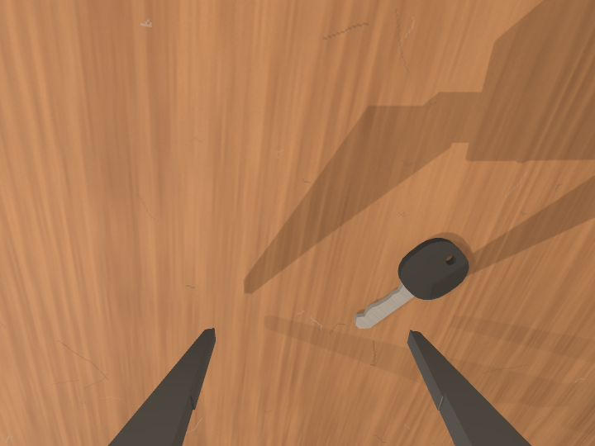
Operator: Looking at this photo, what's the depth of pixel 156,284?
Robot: 11.5 centimetres
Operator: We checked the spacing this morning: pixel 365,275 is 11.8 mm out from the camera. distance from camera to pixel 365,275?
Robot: It looks closer to 11.8 centimetres, so I'd double-check that 11.8 mm.
